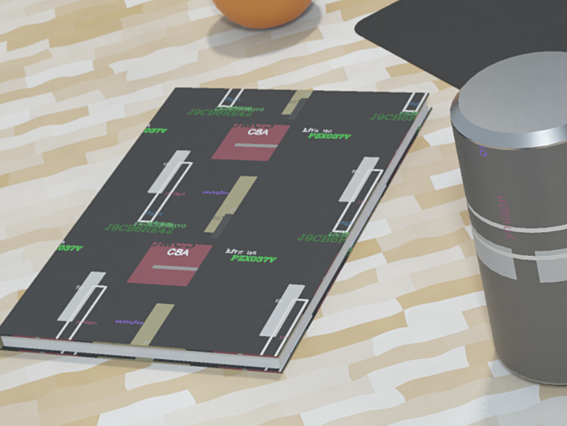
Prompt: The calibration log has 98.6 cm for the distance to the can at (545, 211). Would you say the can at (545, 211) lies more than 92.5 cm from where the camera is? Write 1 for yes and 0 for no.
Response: 1

